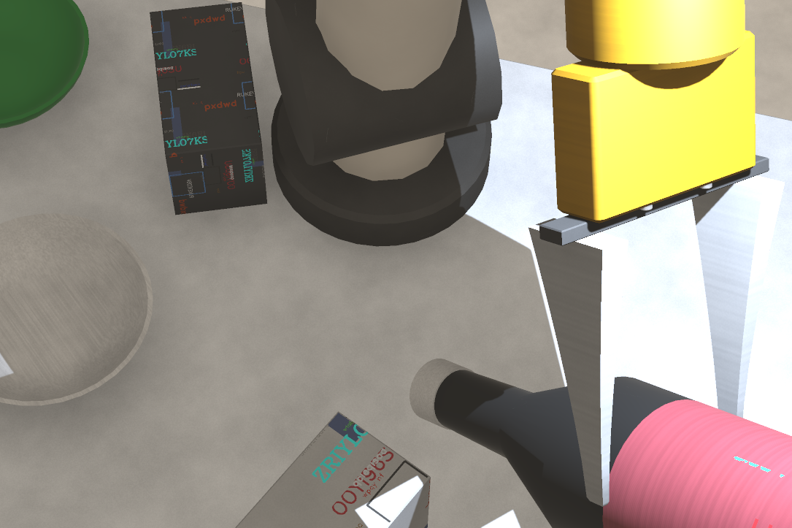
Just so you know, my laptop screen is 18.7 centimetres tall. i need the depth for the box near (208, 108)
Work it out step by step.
Actual size ≈ 13.2 cm
Opposite edges: (197, 6), (220, 209)
Apparent size = √((220 − 197)² + (209 − 6)²) = 204 px
Focal length ≈ 1860 px
Depth = focal length × actual size ÷ apparent size = 1860 × 13.2 ÷ 204 = 120.4 cm
